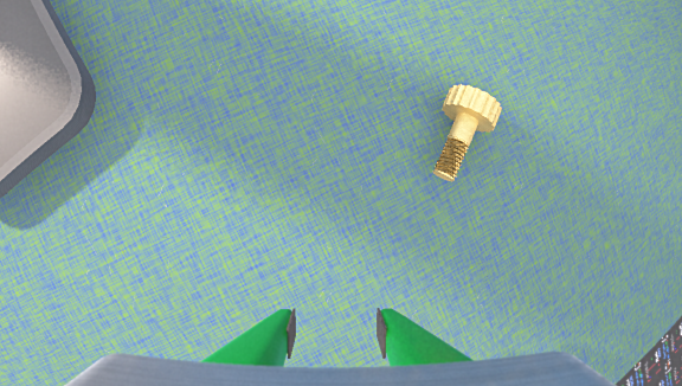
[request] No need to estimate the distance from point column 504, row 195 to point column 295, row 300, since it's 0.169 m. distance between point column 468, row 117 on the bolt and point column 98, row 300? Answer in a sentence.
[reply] As the crow flies, point column 468, row 117 on the bolt to point column 98, row 300 is 0.268 m.
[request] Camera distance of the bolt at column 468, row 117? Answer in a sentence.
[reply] The camera depth at the bolt at column 468, row 117 is 0.277 m.
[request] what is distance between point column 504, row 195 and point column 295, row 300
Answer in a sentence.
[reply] Between point column 504, row 195 and point column 295, row 300, the distance is 0.169 m.
